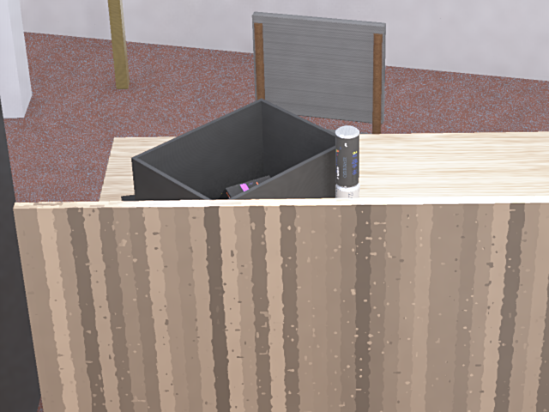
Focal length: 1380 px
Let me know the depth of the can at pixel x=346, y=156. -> around 3.03 meters
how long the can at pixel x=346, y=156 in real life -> around 0.14 meters
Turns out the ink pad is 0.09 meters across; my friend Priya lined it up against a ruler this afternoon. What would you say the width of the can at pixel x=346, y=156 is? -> around 0.05 meters
